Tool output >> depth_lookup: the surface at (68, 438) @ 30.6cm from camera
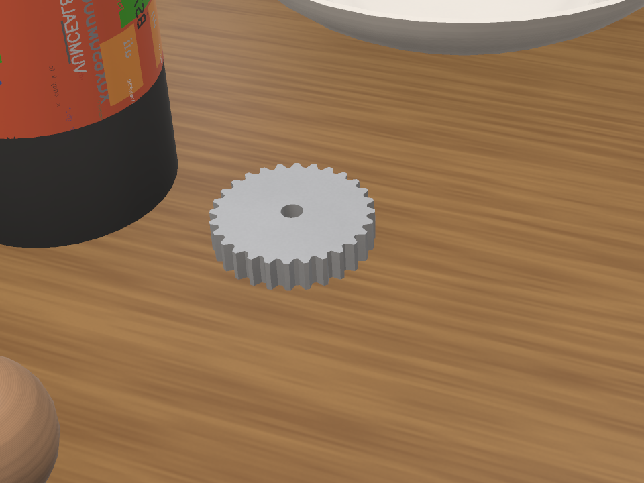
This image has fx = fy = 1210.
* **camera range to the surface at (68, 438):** 30.6cm
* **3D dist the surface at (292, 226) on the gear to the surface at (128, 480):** 9.5cm
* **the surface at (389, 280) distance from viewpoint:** 34.9cm
